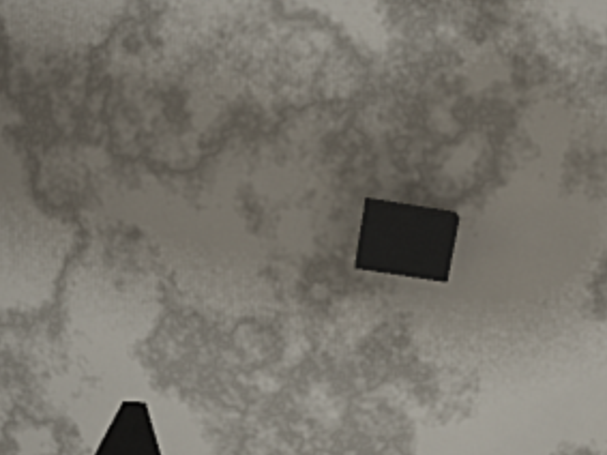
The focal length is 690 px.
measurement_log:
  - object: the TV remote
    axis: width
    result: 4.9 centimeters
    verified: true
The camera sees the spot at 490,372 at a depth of 41.6 centimeters.
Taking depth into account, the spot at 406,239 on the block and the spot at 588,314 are 13.1 centimeters apart.
